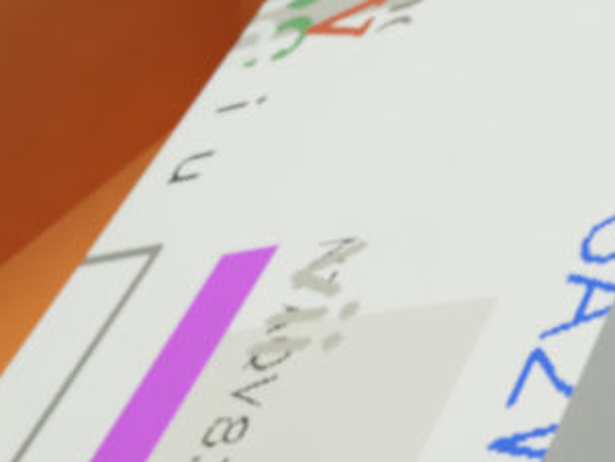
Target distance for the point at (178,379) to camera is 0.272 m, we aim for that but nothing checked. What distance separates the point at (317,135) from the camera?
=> 0.208 m.
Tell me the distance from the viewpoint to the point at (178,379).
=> 0.185 m.
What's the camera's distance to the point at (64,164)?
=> 0.318 m.
